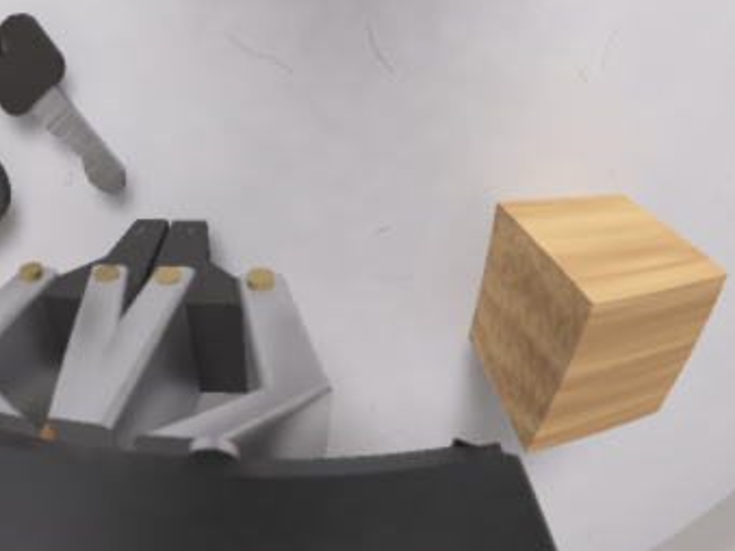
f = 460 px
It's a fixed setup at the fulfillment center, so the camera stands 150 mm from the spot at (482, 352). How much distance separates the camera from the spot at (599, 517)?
approx. 322 mm
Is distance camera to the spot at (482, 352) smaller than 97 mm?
no
